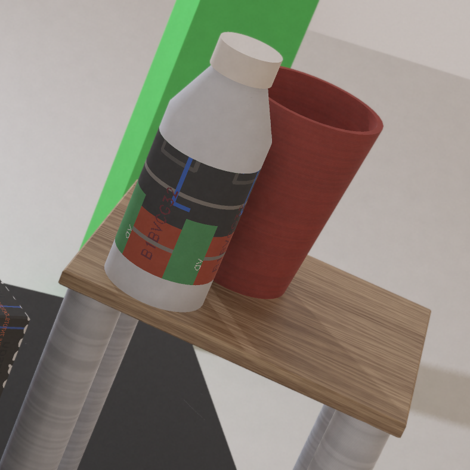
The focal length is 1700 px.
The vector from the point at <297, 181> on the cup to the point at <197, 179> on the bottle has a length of 6.3 cm.
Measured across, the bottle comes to 5 cm.
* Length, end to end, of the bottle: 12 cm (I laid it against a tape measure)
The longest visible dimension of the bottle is 12 cm.
